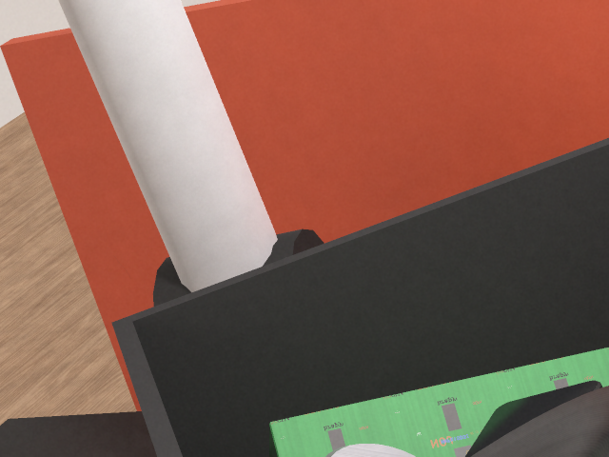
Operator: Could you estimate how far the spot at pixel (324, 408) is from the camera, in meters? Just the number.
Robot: 1.48
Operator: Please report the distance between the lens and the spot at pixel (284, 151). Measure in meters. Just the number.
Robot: 1.93
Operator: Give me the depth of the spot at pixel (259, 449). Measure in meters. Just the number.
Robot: 1.48
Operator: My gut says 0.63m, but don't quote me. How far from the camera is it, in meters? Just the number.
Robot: 1.48
